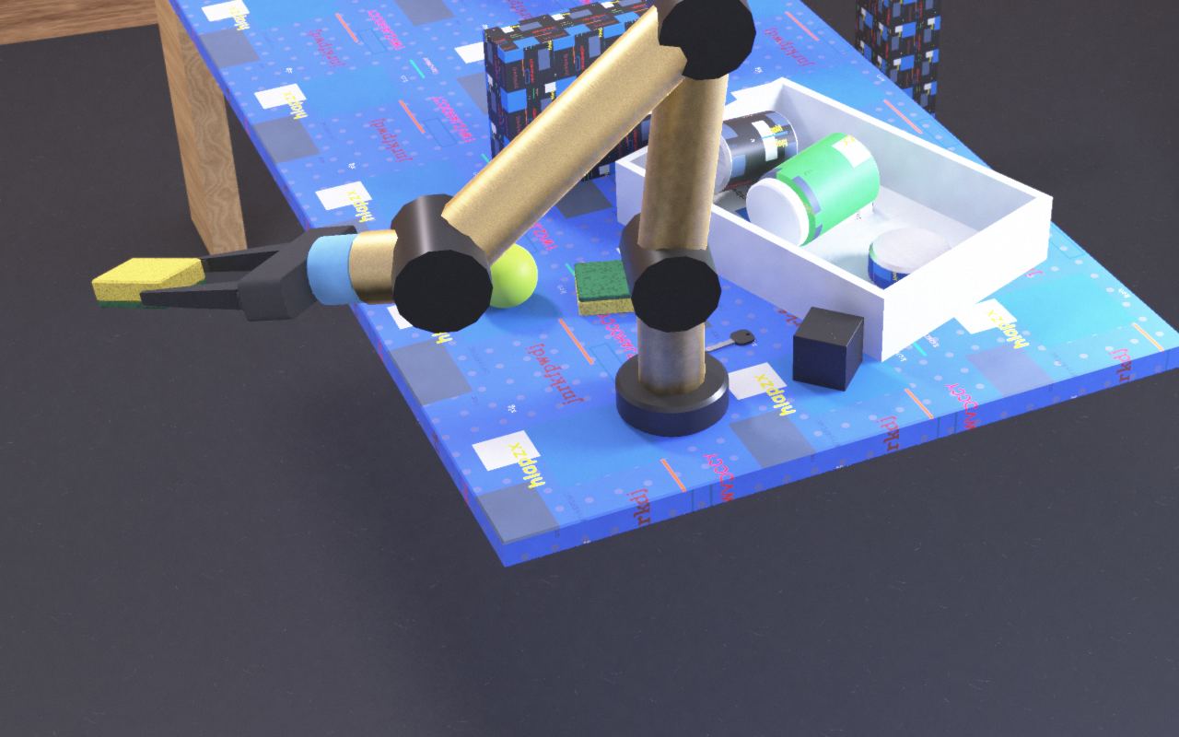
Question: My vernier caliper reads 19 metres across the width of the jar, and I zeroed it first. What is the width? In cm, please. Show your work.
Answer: 19 metres can't be right, so I'll go by the picture.
Distance from the camera ≈ 229.3 cm
Edge pixels: (791, 158), (835, 226)
Size in the image = √((835 - 791)² + (226 - 158)²) = 81 px
Focal length ≈ 2220 px
Actual size = distance from the camera × size in the image / focal length = 229.3 × 81 / 2220 = 8.4 cm
